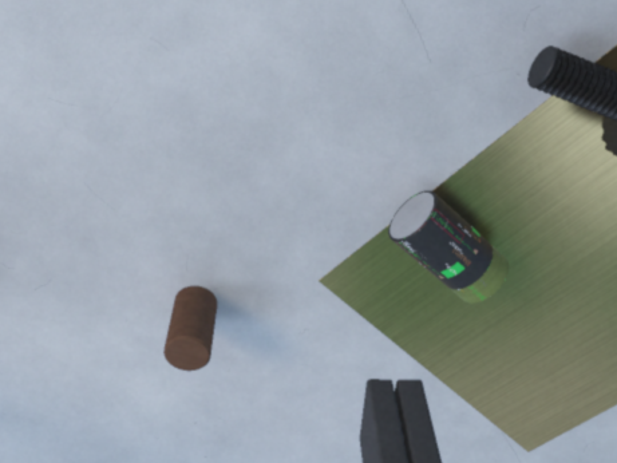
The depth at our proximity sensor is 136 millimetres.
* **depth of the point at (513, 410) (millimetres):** 462
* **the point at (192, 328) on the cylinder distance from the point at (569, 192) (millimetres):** 218
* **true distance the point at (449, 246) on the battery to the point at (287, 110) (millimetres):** 109
